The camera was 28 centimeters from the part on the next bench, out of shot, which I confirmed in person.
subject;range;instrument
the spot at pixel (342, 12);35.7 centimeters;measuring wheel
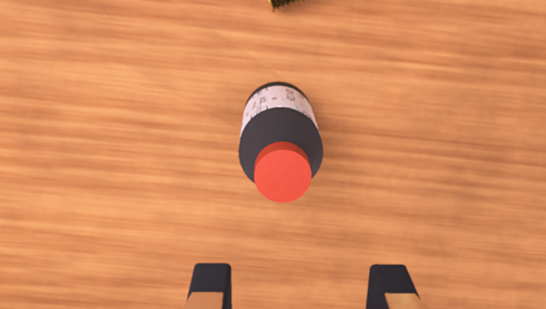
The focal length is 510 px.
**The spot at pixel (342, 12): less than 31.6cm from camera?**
no

